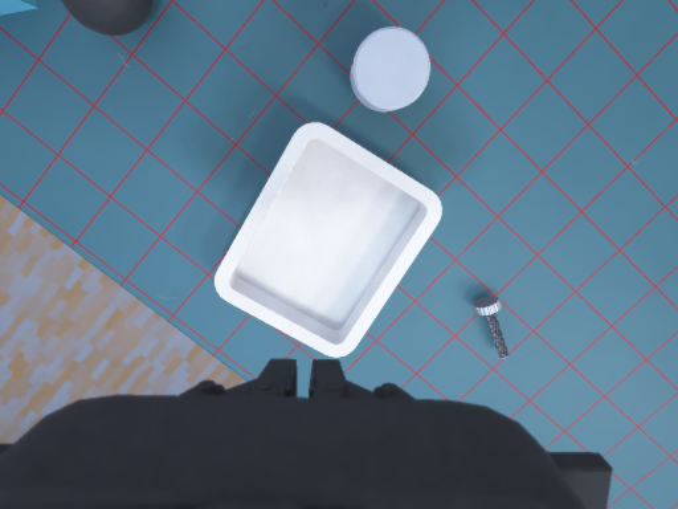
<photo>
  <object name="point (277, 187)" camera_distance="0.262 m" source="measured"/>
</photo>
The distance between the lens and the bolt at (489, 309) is 0.293 m.
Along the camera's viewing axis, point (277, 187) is 0.262 m out.
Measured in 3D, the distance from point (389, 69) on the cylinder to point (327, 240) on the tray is 0.106 m.
